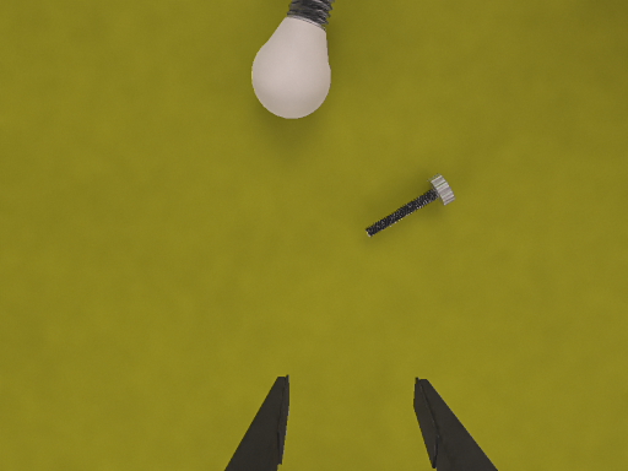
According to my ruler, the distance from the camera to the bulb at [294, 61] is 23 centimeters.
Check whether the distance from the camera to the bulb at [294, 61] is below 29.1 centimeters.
Yes
